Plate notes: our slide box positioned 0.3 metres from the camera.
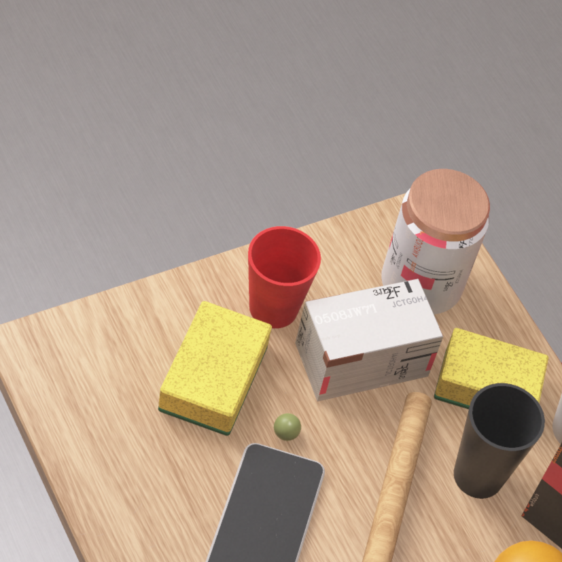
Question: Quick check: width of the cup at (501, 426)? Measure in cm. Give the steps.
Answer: Distance from the camera ≈ 132.3 cm
Edge pixels: (462, 433), (530, 450)
Size in pixels = √((530 − 462)² + (450 − 433)²) = 70 px
Focal length ≈ 1530 px
True size = distance from the camera × size in pixels ÷ focal length = 132.3 × 70 ÷ 1530 = 6.1 cm
